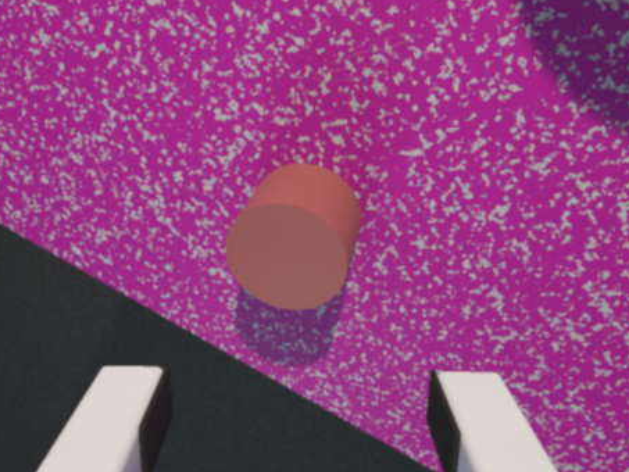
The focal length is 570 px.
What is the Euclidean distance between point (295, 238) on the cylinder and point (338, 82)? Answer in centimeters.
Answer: About 4.2 cm
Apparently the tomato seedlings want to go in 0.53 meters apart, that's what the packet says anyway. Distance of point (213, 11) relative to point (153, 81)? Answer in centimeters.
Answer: About 2.7 cm
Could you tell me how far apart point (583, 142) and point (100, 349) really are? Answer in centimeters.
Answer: About 118.4 cm
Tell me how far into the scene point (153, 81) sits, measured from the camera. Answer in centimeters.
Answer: About 15.8 cm
